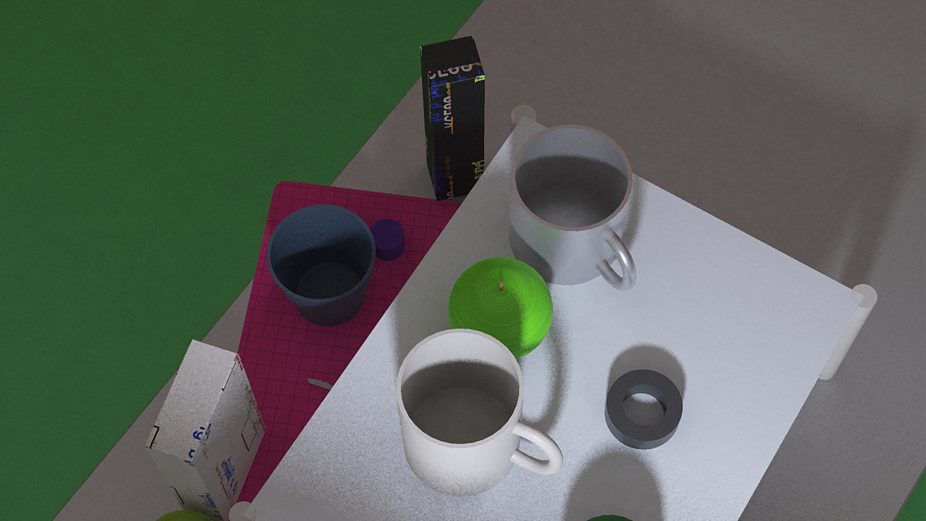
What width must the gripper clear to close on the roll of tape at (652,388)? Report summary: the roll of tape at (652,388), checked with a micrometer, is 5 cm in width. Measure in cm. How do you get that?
Real span ≈ 5.0 cm (from the question)
Answer: 5.0 cm
